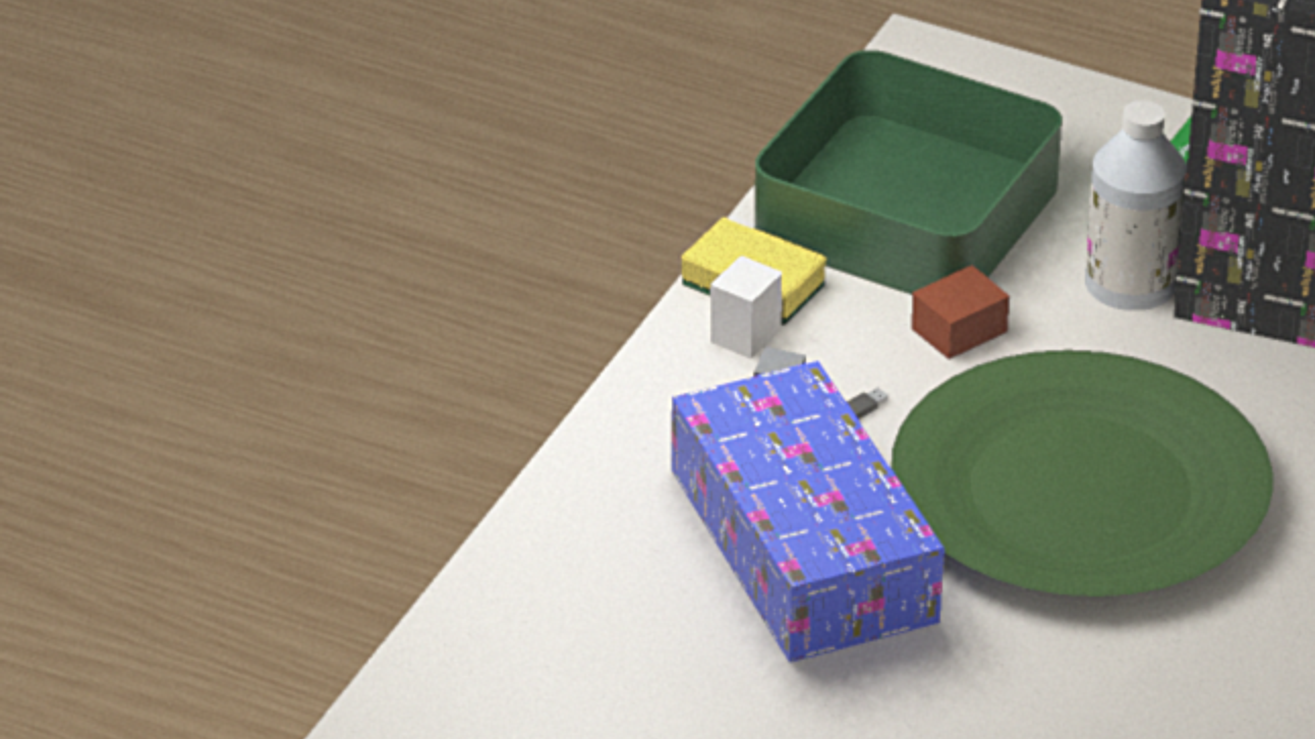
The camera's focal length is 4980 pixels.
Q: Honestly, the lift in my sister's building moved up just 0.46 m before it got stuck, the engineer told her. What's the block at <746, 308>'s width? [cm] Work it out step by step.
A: Distance from the camera: about 358.9 cm
Endpoints: (711, 307), (780, 307)
Size in the image = 780 - 711 = 69 px
Real size = distance from the camera * size in the image / focal length = 358.9 * 69 / 4980 = 5.0 cm
